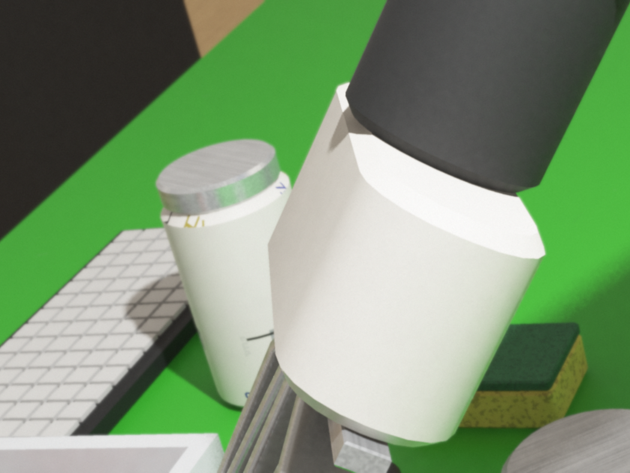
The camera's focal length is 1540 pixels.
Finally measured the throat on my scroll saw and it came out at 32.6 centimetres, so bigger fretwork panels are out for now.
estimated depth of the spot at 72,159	246 centimetres
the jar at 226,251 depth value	80.2 centimetres
